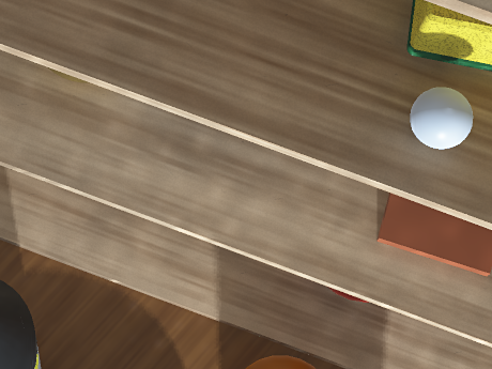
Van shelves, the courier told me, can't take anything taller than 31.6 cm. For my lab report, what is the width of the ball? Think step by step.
Depth ≈ 57.2 cm
Edge pixels: (410, 117), (472, 117)
Size in pixels = 472 - 410 = 62 px
Focal length ≈ 1290 px
True size = depth * size in pixels / focal length = 57.2 * 62 / 1290 = 2.7 cm
